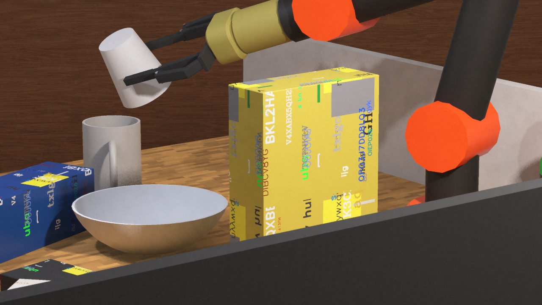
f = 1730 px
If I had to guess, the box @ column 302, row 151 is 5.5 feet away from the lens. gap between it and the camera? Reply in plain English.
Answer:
Close to 6 feet.
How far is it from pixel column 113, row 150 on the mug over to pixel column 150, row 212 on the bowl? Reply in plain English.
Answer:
It's about 0.3 feet.
